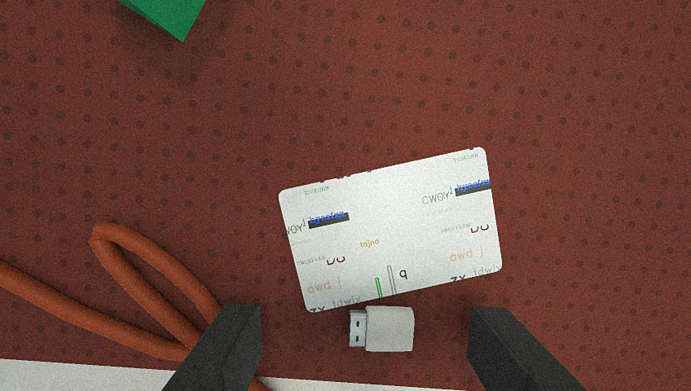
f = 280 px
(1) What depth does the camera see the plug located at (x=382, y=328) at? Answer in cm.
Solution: Roughly 11.1 centimetres.
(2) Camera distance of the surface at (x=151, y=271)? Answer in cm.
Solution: Roughly 11.5 centimetres.
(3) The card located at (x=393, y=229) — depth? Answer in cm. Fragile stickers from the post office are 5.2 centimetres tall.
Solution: Roughly 11.5 centimetres.
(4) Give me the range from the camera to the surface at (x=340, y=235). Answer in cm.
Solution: Roughly 11.5 centimetres.
